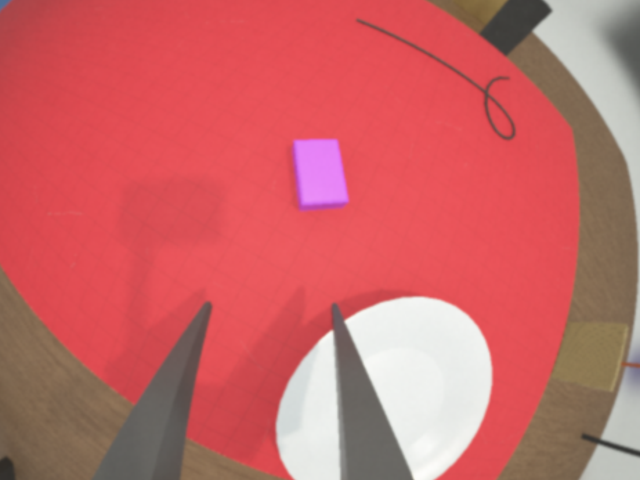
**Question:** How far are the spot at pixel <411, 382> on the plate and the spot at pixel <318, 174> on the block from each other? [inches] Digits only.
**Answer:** 6.2

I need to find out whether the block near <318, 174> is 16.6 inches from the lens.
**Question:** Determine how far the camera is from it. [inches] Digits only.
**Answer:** 6.3

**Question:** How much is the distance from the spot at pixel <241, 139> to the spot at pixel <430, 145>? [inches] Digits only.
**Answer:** 6.1

